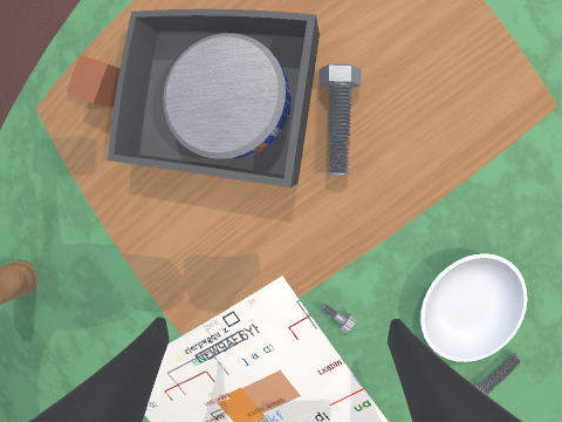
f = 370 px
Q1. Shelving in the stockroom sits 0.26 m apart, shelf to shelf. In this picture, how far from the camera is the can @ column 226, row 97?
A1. 0.227 m

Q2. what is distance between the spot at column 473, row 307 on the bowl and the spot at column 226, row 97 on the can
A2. 0.236 m

